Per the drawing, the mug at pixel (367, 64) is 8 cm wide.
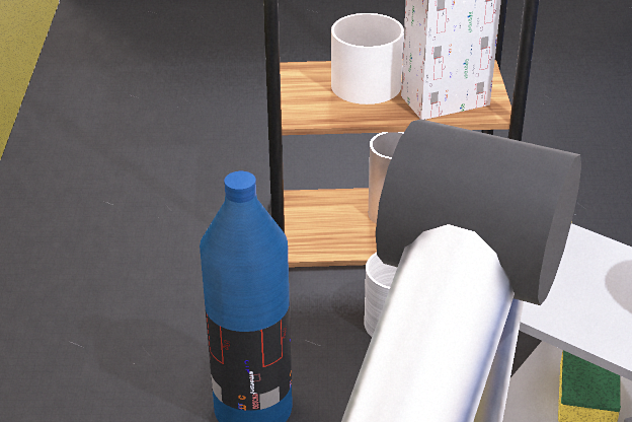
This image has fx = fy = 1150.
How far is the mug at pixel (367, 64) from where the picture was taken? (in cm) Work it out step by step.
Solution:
Physical size ≈ 8.0 cm (your figure)
Edge pixels: (331, 58), (401, 58)
Apparent size = 401 - 331 = 70 px
Distance = focal length * physical size / apparent size = 1150 * 8.0 / 70 = 131.4 cm
